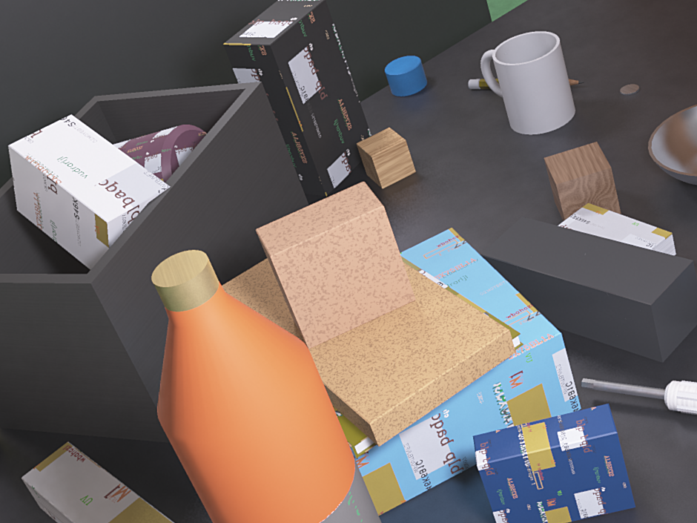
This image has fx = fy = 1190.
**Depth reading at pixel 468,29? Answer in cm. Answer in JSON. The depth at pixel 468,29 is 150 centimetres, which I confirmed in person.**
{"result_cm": 150}

